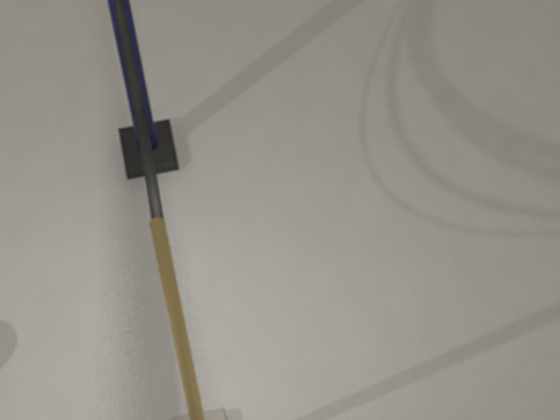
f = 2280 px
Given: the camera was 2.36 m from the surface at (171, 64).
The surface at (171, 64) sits 2.36 m from the camera.
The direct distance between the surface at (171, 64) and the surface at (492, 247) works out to 0.41 m.
